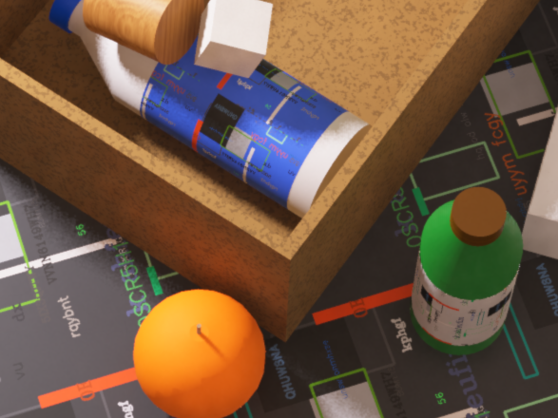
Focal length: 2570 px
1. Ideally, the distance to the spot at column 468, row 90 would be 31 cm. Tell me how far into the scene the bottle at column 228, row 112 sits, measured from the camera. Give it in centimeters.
151 centimetres
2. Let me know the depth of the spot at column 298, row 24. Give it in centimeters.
161 centimetres
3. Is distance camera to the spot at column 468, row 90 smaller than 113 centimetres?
no
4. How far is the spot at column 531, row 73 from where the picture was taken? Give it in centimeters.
160 centimetres
